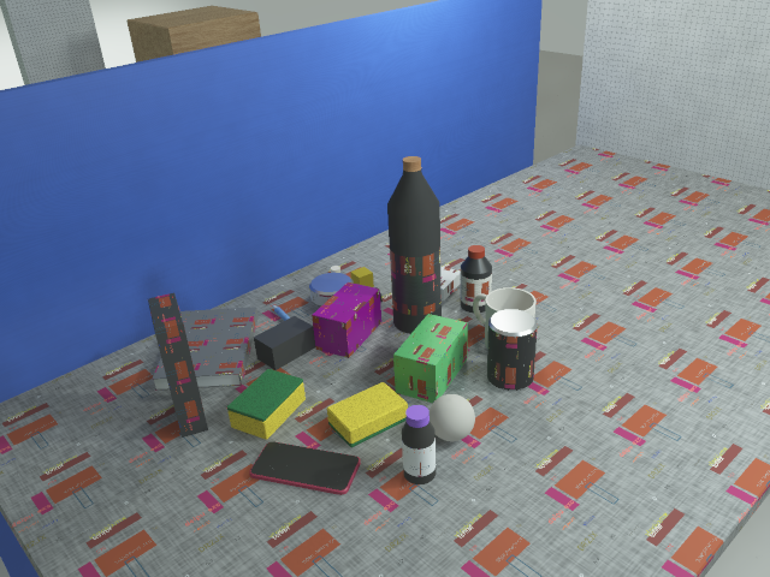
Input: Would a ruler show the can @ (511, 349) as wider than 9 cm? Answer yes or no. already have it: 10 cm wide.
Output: yes
